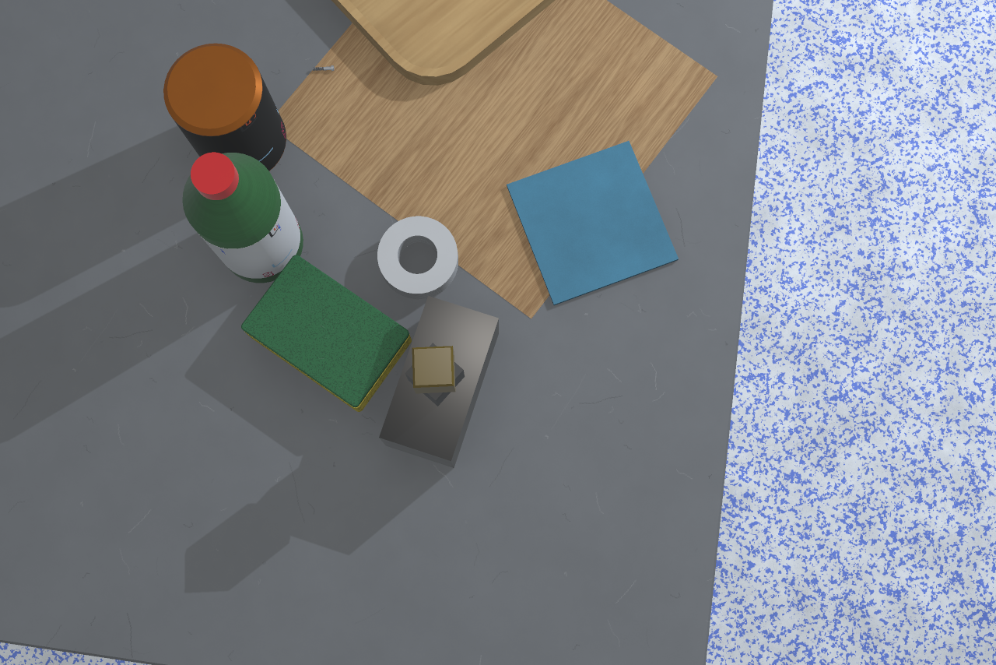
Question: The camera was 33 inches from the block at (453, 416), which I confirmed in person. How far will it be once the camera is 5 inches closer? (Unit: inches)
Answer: 28

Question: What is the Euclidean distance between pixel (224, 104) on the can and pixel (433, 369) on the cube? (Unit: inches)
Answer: 10

